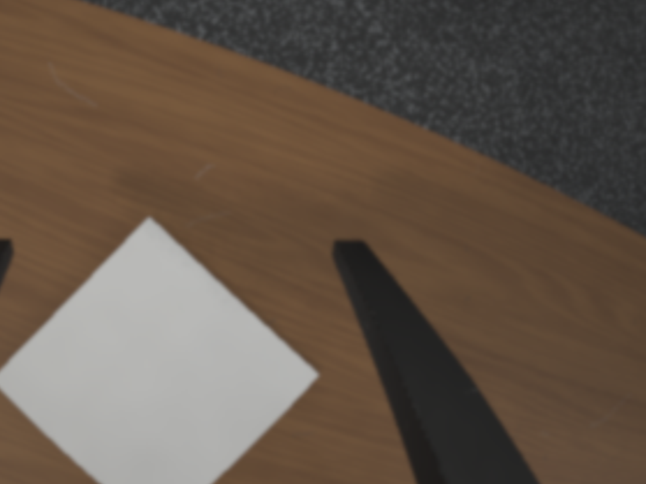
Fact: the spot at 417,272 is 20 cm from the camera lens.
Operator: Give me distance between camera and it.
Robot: 20 cm
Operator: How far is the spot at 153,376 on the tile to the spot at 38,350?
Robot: 4 cm
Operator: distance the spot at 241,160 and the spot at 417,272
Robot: 7.7 cm
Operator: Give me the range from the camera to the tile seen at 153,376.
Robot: 16.9 cm
